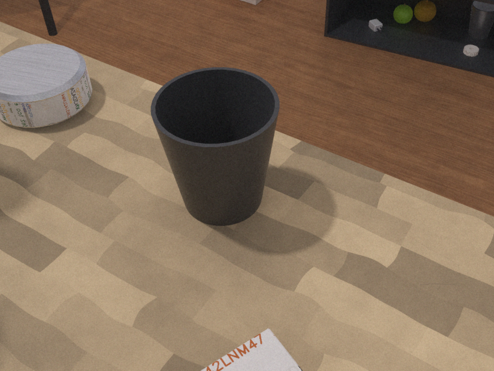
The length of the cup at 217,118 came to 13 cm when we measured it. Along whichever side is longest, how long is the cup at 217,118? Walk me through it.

Actual span ≈ 13.0 cm (given)
No estimate is needed, so the answer is 13.0 cm.
